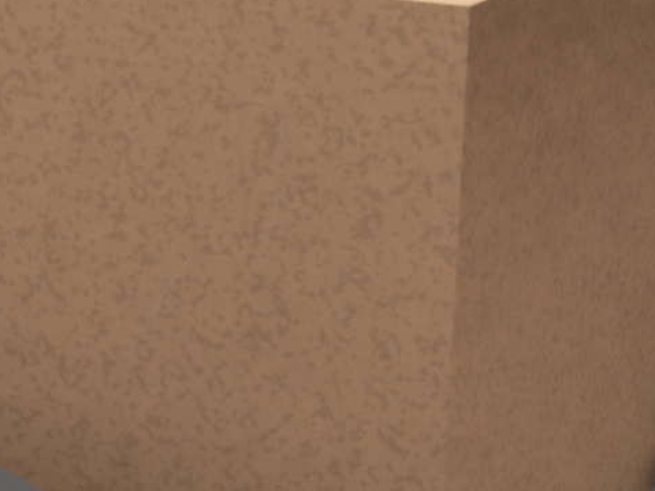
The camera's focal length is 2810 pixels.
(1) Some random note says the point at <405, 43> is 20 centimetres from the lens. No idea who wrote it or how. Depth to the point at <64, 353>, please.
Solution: Relative to the camera, the point at <64, 353> sits at a depth of 46.6 centimetres.
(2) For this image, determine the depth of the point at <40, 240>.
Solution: In camera coordinates, the point at <40, 240> has a depth of 46.3 centimetres.
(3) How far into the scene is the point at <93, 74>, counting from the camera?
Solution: The z-distance from the camera to the point at <93, 74> is 45.3 centimetres.
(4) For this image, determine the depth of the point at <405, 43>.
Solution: The distance from the camera to the point at <405, 43> is 43.2 centimetres.
